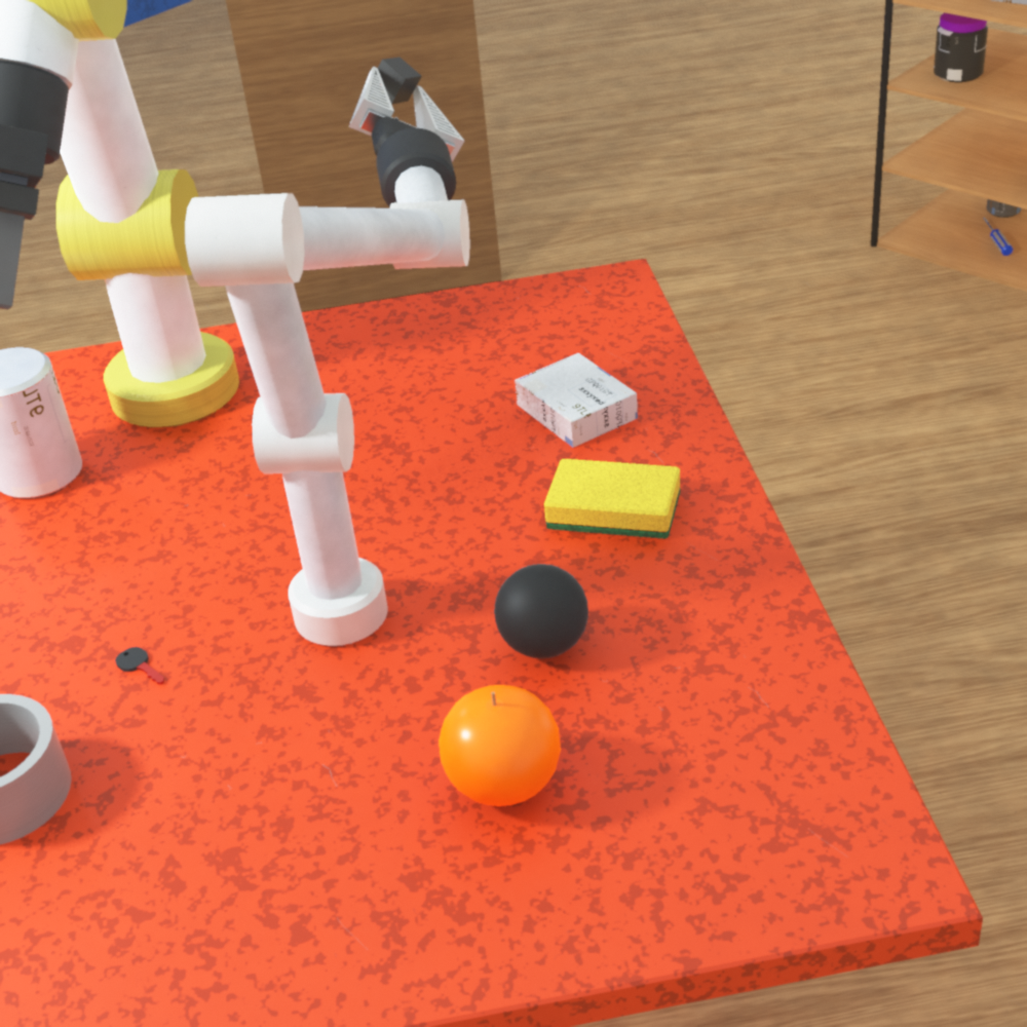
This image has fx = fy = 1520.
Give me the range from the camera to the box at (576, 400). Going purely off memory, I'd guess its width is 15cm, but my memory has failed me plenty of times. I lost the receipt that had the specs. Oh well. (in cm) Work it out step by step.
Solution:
Real size ≈ 7.8 cm
Opposite edges: (535, 417), (617, 380)
Size in the image = √((617 - 535)² + (417 - 380)²) = 90 px
Distance = focal length × real size / size in the image = 1520 × 7.8 / 90 = 131.7 cm
